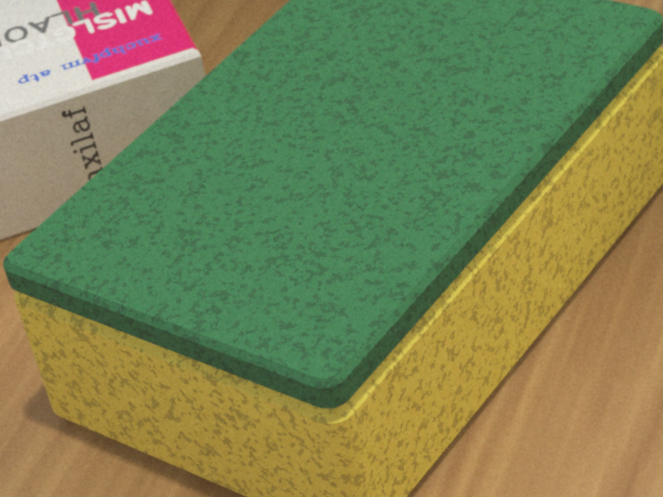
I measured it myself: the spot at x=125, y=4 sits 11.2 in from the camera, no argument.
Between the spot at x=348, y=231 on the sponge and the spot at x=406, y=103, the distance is 1 in.
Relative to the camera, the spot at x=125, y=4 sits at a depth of 11.2 in.
